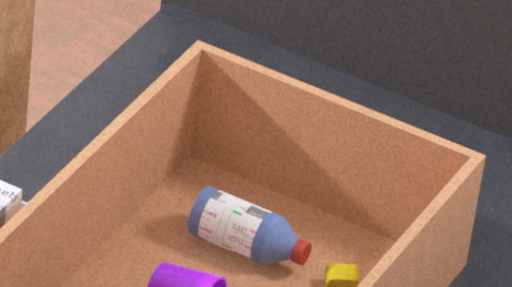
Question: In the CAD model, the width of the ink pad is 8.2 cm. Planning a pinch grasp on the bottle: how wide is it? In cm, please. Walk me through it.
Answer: Depth ≈ 412.9 cm
Edges: (240, 255), (260, 208)
Size in the image = sqrt((260 - 240)^2 + (255 - 208)^2) = 51 px
Focal length ≈ 3390 px
Real size = depth * size in the image / focal length = 412.9 * 51 / 3390 = 6.2 cm
